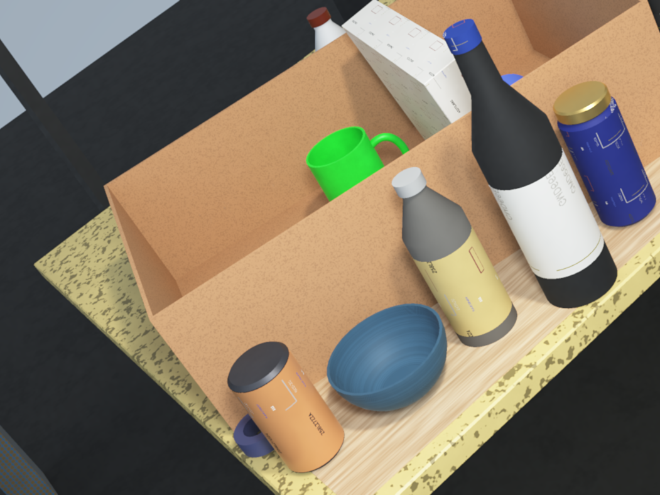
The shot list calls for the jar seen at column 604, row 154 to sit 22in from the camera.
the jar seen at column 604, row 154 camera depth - 44in
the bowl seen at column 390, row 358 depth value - 46in
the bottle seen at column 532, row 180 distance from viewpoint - 40in
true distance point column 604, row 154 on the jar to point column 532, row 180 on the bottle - 5in
